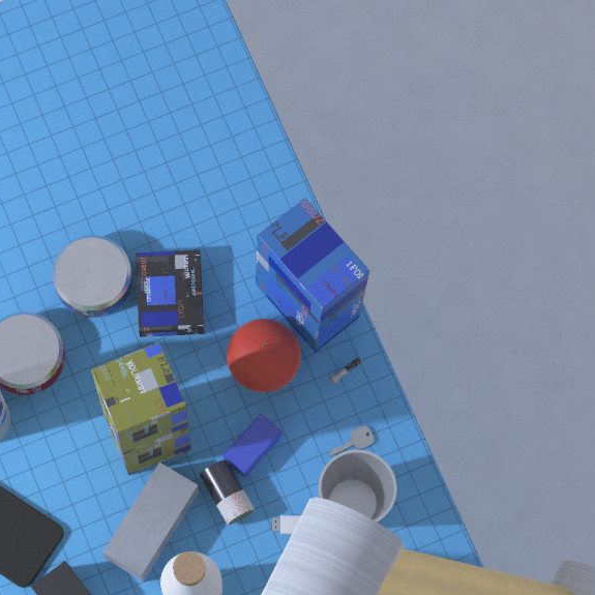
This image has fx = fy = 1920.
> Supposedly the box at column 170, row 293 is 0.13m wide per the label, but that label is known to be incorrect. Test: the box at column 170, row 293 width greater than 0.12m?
no
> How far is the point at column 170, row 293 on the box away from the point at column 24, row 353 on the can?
I get 0.17m.
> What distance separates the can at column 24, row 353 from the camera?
Estimated at 2.04m.
